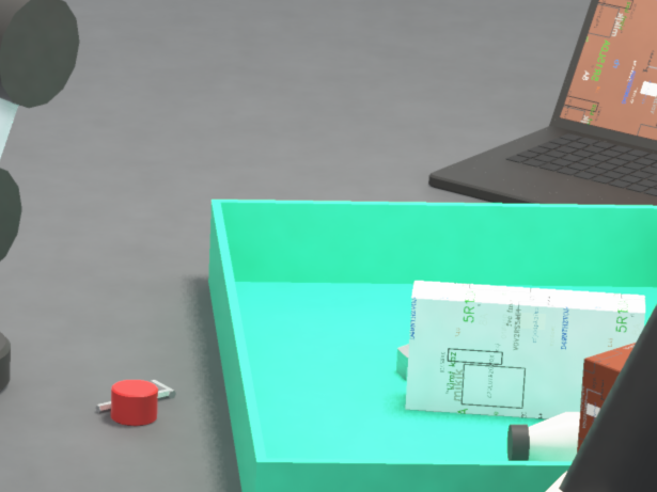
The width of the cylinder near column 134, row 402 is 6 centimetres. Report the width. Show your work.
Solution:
Physical size ≈ 6.0 cm (given)
So the width is 6.0 cm.
